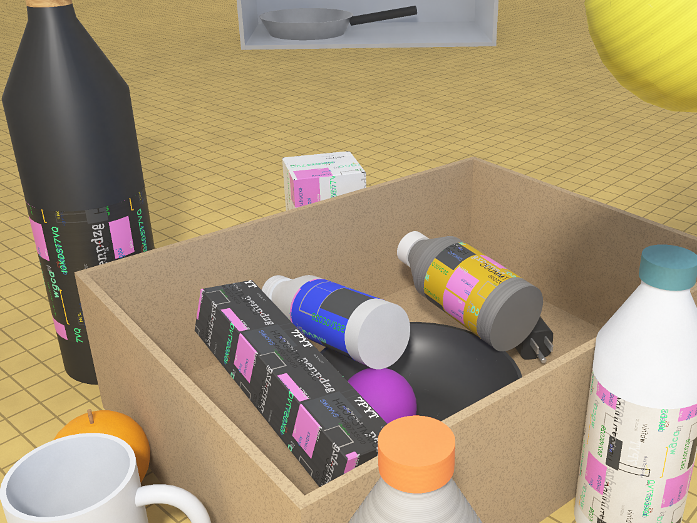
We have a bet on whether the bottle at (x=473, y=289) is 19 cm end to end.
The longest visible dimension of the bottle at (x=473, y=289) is 14 cm.
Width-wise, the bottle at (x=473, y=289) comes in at 6 cm.
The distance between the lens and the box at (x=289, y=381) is 48 cm.
